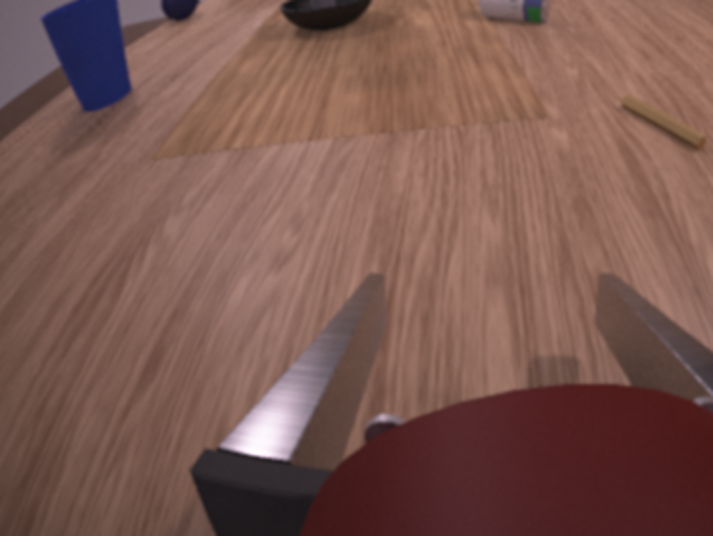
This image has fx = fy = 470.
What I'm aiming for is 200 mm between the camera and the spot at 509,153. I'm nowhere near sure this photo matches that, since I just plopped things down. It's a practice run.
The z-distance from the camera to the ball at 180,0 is 540 mm.
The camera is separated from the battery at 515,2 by 347 mm.
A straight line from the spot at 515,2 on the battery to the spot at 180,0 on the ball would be 452 mm long.
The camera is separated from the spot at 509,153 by 216 mm.
